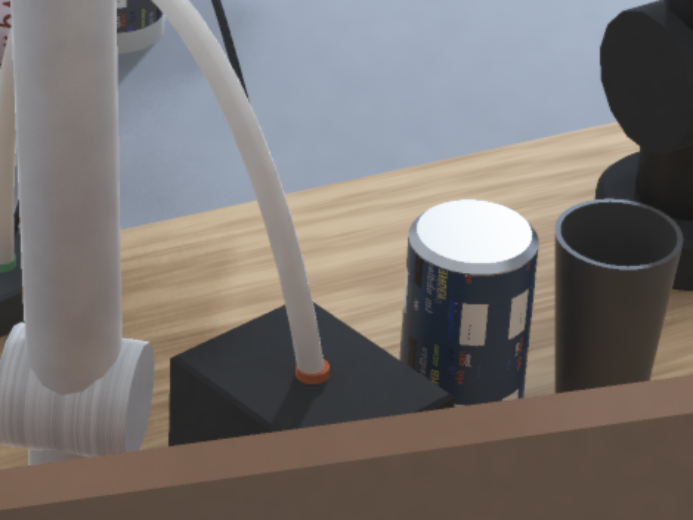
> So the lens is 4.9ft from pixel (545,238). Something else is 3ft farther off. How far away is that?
7.9ft
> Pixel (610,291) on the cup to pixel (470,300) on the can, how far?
approximately 0.2ft
